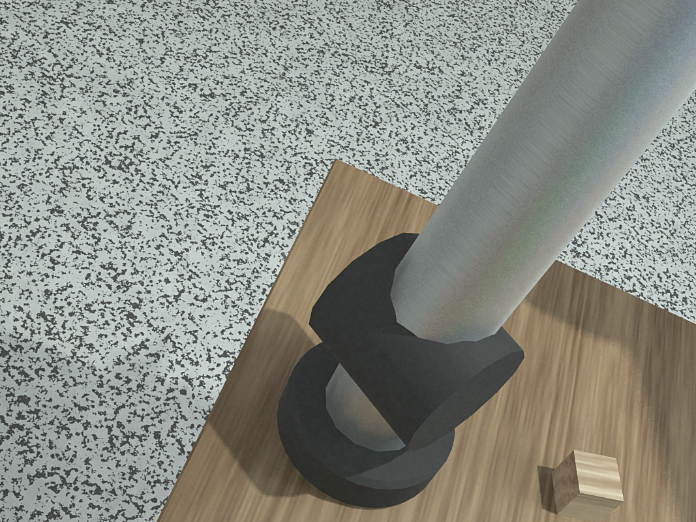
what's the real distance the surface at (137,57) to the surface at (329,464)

157.8 cm

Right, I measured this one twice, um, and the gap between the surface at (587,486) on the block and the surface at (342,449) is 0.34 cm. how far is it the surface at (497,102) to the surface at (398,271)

185 cm

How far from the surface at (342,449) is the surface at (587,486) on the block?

It looks closer to 18.2 cm, so I'd double-check that 0.34 cm.

